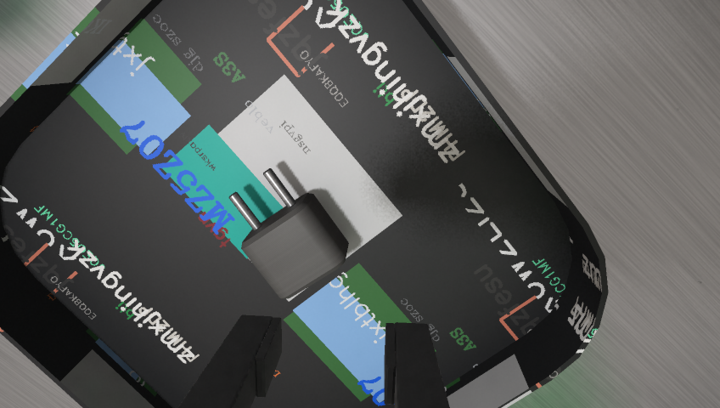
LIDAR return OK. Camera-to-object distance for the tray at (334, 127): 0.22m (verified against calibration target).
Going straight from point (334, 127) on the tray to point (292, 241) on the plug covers 0.05m.
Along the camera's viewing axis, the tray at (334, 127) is 0.22m out.
